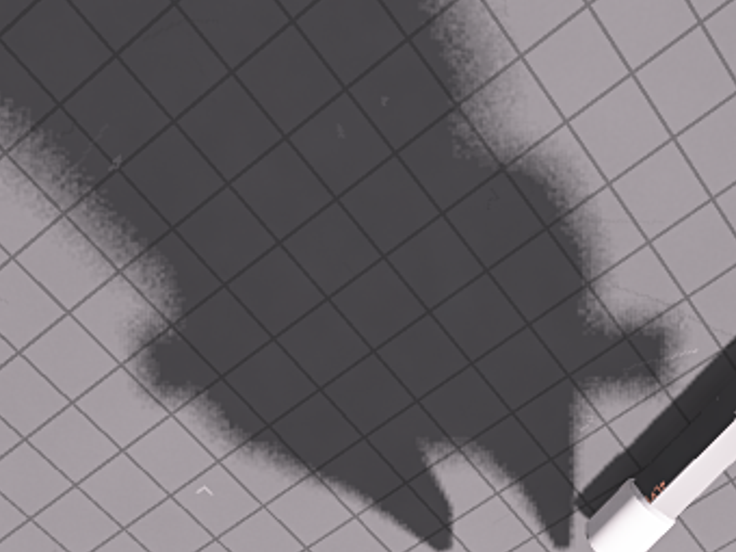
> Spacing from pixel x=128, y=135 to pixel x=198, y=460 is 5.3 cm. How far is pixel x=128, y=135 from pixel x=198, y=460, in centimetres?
According to the information above, 5.3 cm.
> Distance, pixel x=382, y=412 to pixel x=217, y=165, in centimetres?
4.6 cm
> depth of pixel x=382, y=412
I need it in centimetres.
That's 13.4 cm.
